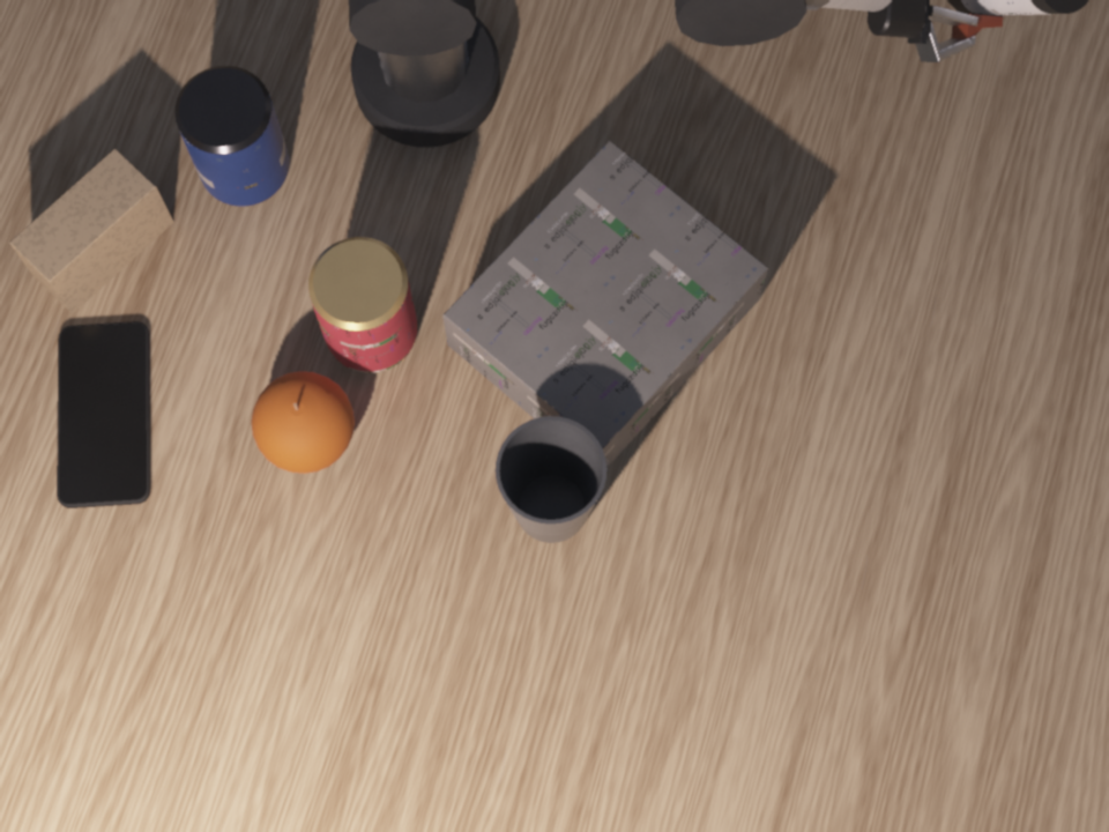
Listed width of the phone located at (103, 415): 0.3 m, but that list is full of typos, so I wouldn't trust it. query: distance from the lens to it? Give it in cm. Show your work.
Physical size ~ 7.1 cm
Edges: (58, 414), (149, 414)
Size in pixels = 149 - 58 = 91 px
Focal length ~ 1930 px
Depth = focal length * physical size / size in pixels = 1930 * 7.1 / 91 = 150.6 cm
